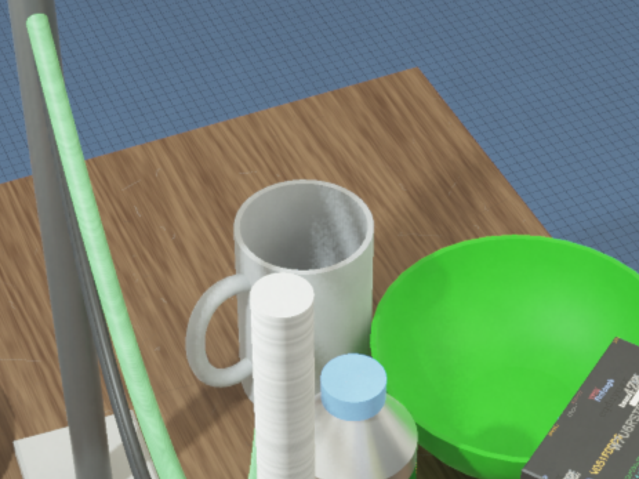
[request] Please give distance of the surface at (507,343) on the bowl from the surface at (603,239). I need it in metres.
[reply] Approximately 1.022 metres
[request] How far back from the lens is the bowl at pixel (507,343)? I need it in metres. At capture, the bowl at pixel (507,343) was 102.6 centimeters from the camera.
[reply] 1.026 metres
